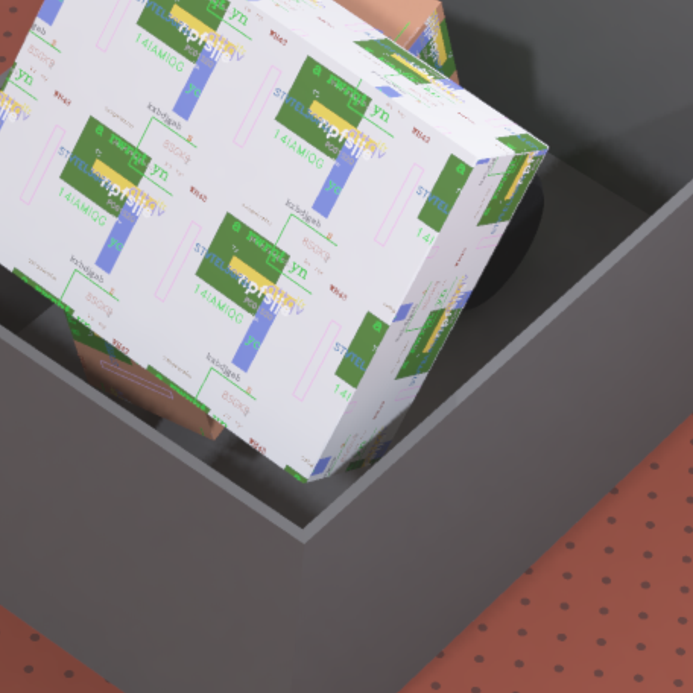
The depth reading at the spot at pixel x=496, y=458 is 1.9 m.
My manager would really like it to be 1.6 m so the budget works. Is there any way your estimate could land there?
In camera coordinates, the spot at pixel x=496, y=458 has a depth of 1.9 m.
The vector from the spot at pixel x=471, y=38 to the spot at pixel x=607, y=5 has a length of 0.1 m.
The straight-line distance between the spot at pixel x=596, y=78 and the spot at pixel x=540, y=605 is 0.3 m.
